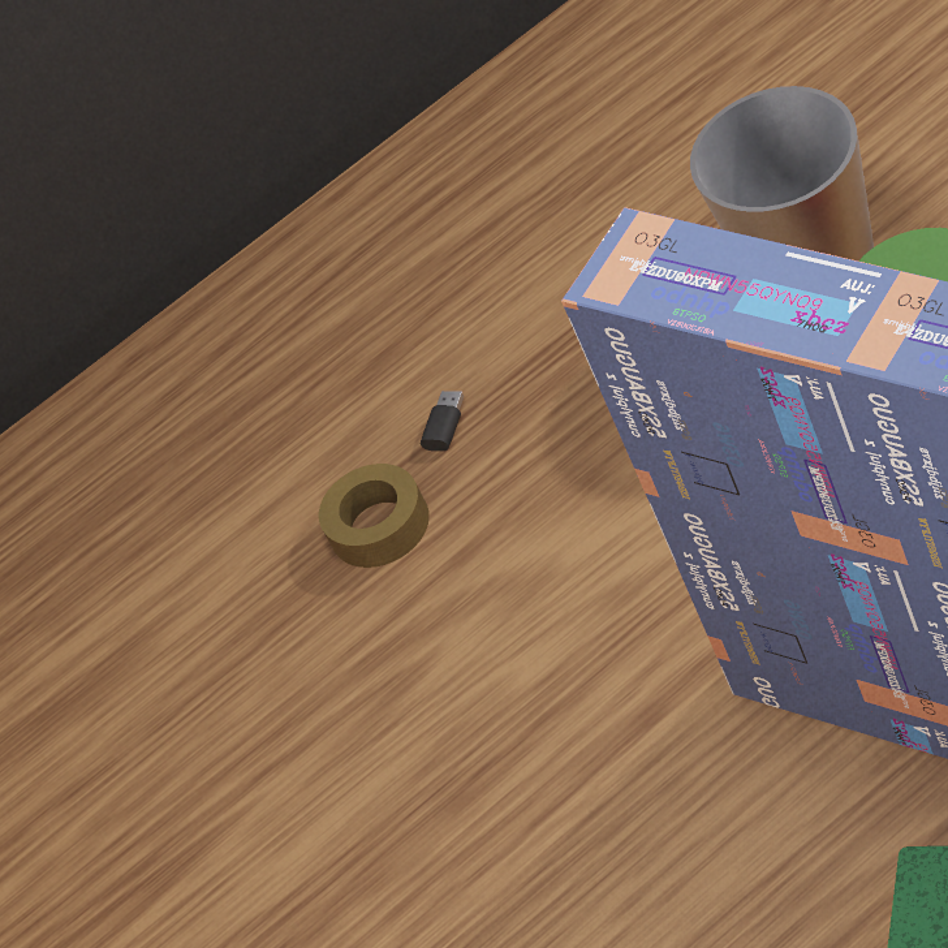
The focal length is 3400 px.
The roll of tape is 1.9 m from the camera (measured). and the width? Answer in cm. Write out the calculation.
Distance from the camera = 190.0 cm (as stated)
Opposite edges: (328, 538), (420, 492)
Size in the image = √((420 − 328)² + (538 − 492)²) = 103 px
Actual size = distance from the camera × size in the image ÷ focal length = 190.0 × 103 ÷ 3400 = 5.8 cm
